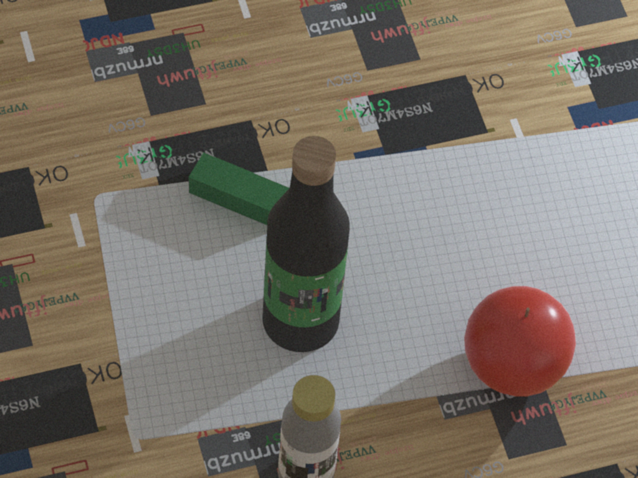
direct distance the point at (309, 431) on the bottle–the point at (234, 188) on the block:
0.27 metres
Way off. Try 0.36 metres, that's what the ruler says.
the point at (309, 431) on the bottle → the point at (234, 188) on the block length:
0.36 metres
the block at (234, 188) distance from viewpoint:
2.38 metres
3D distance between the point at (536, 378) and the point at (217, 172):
0.41 metres
